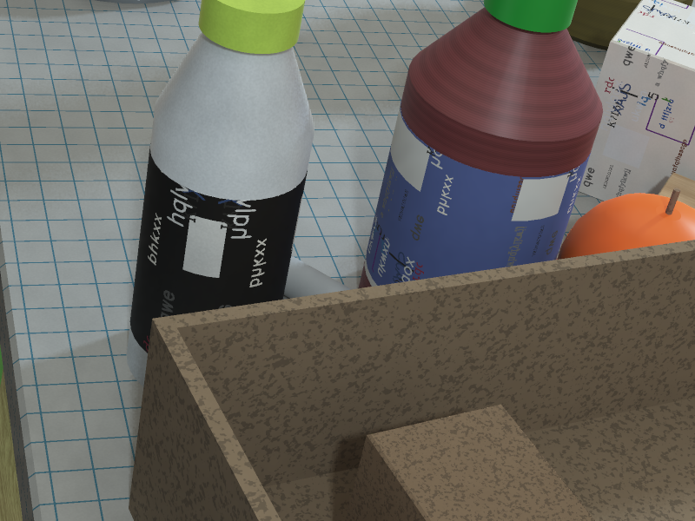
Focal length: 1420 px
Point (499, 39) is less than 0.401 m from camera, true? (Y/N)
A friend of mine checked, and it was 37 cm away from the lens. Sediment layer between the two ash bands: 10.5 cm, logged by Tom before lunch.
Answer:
Y
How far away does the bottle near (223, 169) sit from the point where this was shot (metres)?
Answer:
about 0.335 m
